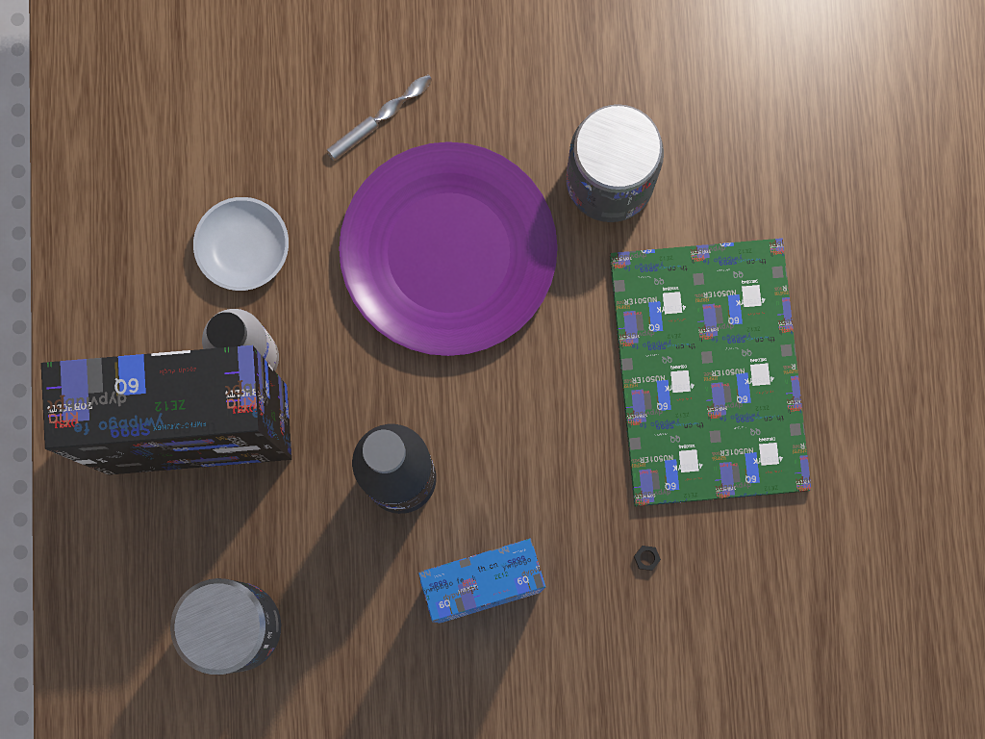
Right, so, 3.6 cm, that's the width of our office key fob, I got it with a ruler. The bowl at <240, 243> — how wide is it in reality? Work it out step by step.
Depth: about 154.1 cm
Edges: (193, 243), (288, 243)
Size in the image = 288 - 193 = 95 px
Focal length: about 1810 px
True size = depth * size in the image / focal length = 154.1 * 95 / 1810 = 8.1 cm
